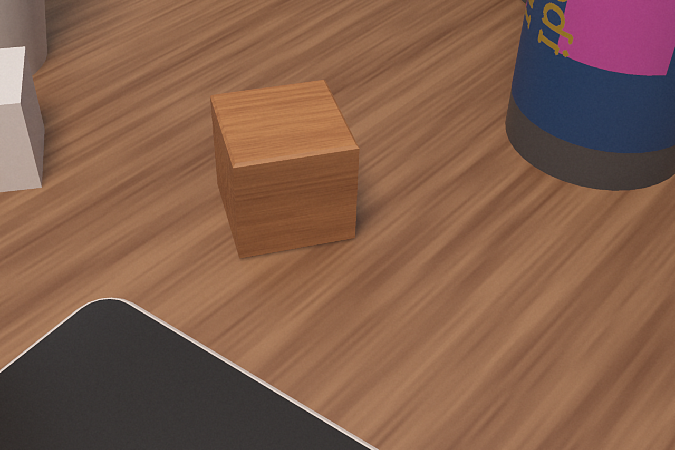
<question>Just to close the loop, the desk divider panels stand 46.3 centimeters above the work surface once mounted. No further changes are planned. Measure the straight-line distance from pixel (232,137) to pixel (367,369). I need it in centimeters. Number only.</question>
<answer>7.2</answer>
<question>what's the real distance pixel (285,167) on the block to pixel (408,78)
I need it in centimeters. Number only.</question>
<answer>10.7</answer>
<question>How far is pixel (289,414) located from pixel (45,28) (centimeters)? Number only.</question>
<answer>19.3</answer>
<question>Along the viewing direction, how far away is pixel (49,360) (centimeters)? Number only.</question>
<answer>21.9</answer>
